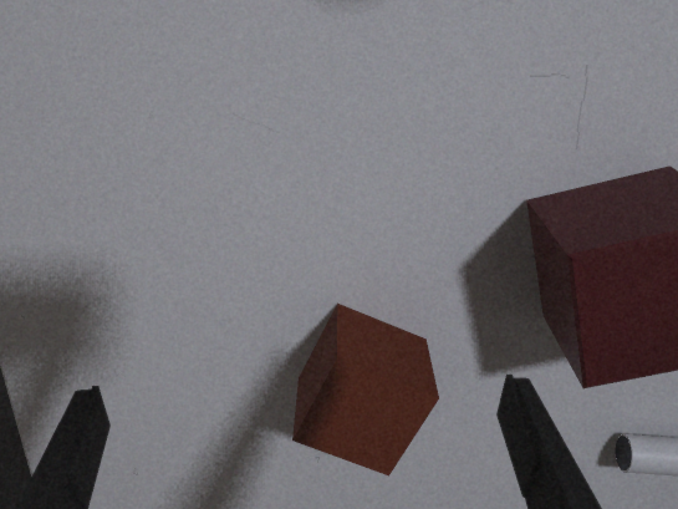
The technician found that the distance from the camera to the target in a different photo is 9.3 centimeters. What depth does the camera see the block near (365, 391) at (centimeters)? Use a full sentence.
Seen from the camera, the block near (365, 391) lies at a depth of 21 cm.

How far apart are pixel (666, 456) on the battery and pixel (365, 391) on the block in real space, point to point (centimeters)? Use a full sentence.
Going straight from pixel (666, 456) on the battery to pixel (365, 391) on the block covers 12.5 cm.

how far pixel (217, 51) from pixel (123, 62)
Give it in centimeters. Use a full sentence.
The straight-line distance between pixel (217, 51) and pixel (123, 62) is 2.9 cm.

